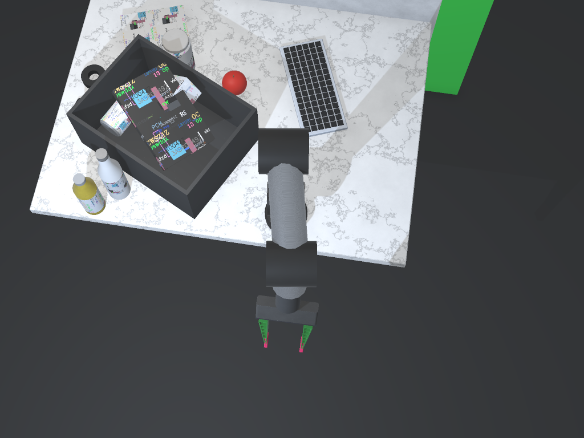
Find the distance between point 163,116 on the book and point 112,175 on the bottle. roughly 0.2 m
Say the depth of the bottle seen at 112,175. roughly 2.06 m
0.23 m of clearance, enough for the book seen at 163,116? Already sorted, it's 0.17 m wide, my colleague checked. yes
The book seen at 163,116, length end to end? roughly 0.24 m
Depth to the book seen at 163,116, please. roughly 2.12 m
